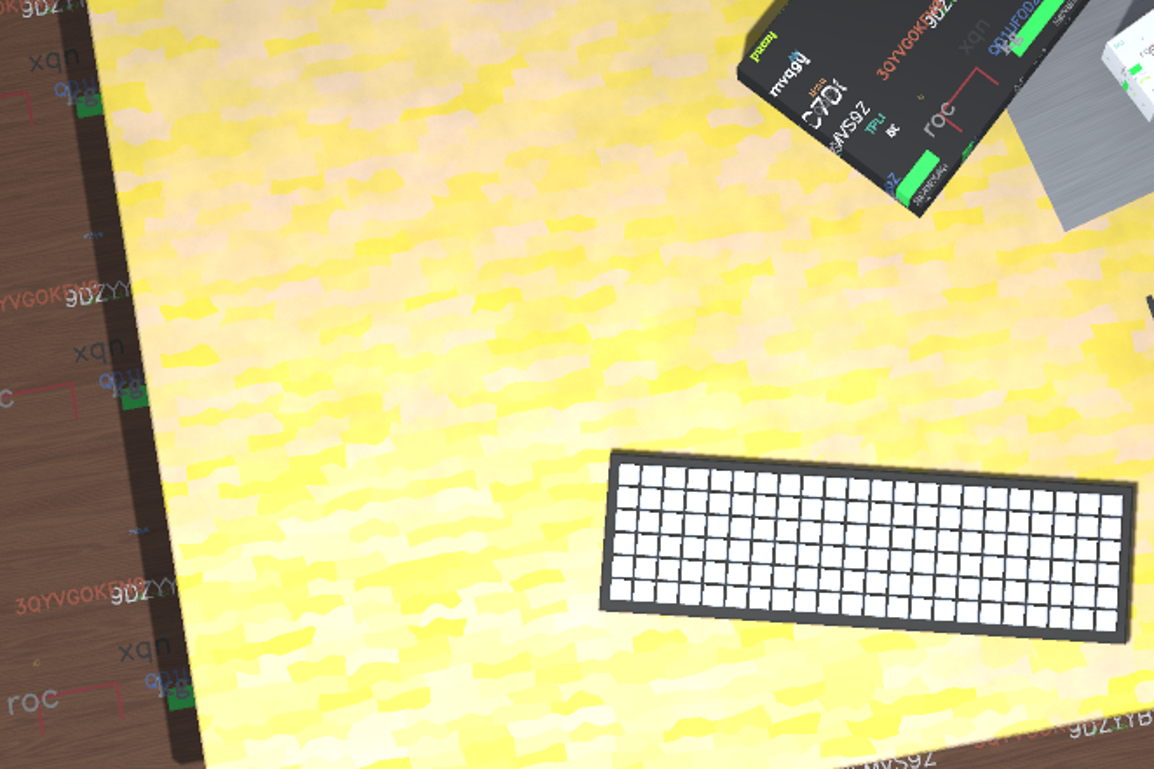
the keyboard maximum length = 0.43 m
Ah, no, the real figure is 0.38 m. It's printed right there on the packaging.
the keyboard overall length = 0.38 m
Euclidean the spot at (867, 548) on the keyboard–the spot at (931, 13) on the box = 0.39 m
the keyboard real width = 0.11 m
